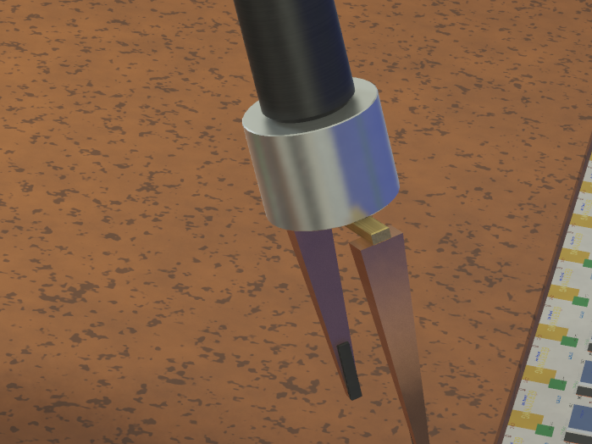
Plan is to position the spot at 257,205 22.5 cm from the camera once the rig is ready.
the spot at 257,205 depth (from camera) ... 213.4 cm.
